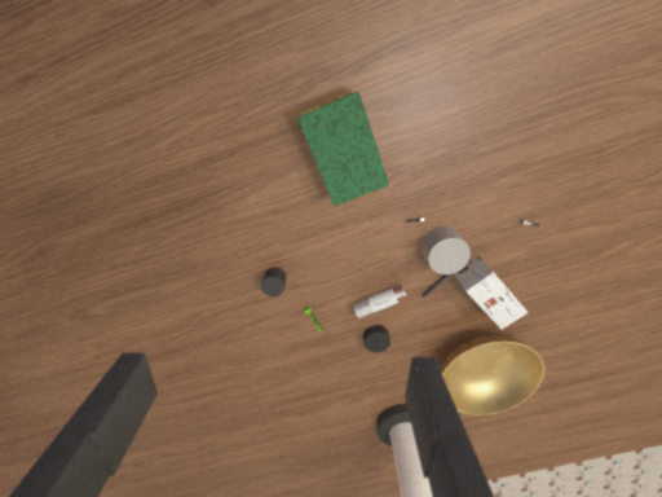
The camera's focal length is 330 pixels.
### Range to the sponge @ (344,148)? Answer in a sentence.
In camera coordinates, the sponge @ (344,148) has a depth of 325 mm.

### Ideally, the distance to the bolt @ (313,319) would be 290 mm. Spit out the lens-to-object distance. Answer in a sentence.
The camera sees the bolt @ (313,319) at a depth of 461 mm.

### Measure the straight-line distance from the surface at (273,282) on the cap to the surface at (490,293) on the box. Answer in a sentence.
Going straight from the surface at (273,282) on the cap to the surface at (490,293) on the box covers 264 mm.

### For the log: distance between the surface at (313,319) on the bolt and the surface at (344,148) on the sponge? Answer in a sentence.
The surface at (313,319) on the bolt and the surface at (344,148) on the sponge are 240 mm apart.

